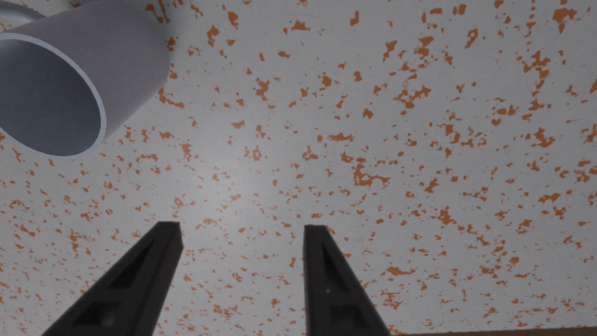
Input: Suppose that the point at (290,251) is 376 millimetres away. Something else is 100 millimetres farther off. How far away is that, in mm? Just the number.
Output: 476
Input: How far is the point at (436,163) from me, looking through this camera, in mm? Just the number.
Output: 305
